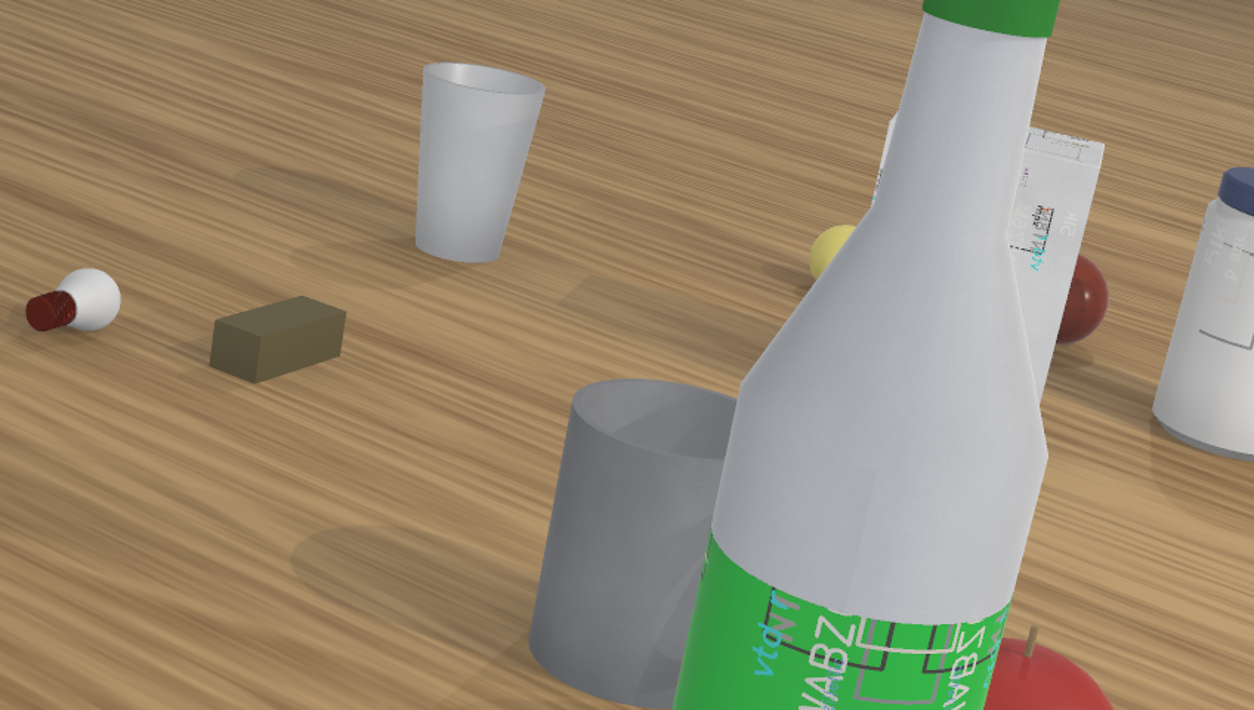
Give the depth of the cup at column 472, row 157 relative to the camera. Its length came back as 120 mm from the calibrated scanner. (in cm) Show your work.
True size = 12.0 cm (as stated)
Edge pixels: (464, 260), (485, 67)
Size in pixels = √((485 - 464)² + (260 - 67)²) = 194 px
Focal length ≈ 2140 px
Depth = focal length · true size / size in pixels = 2140 · 12.0 / 194 = 132.4 cm
